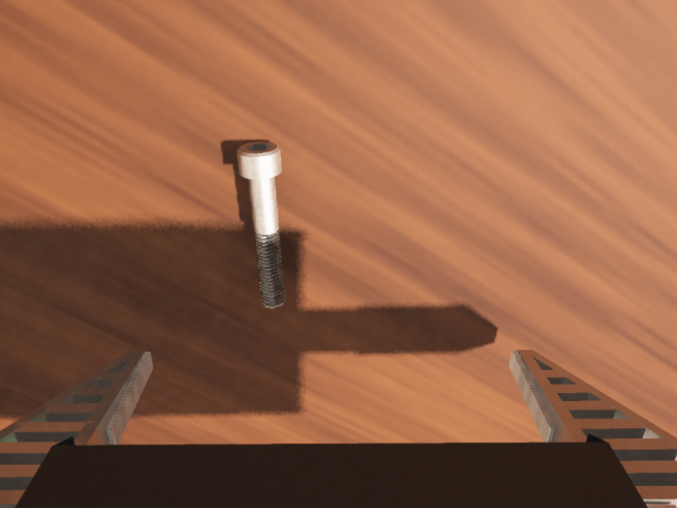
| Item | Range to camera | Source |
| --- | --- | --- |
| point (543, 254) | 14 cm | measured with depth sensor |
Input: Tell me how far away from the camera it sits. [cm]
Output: 14
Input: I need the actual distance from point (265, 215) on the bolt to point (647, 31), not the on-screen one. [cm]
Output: 9.1
